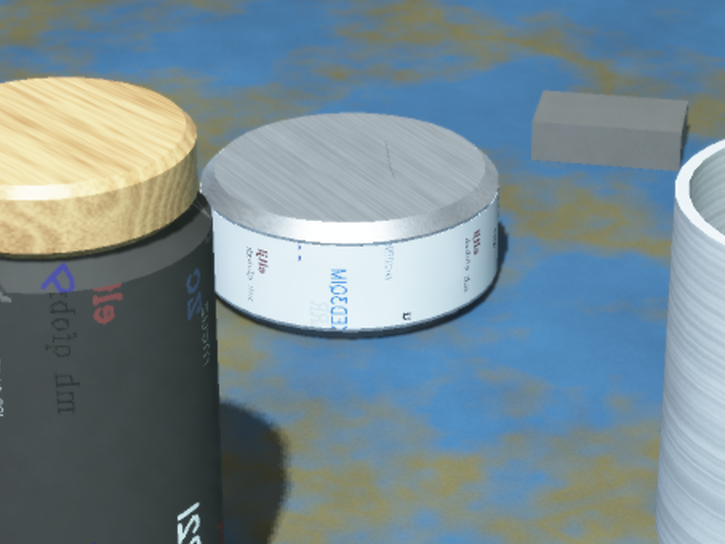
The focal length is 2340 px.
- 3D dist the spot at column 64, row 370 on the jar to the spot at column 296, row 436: 6.3 inches
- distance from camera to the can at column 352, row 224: 24.8 inches
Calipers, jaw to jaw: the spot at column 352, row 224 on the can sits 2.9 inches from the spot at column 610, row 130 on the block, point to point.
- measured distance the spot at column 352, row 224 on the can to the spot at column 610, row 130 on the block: 2.9 inches
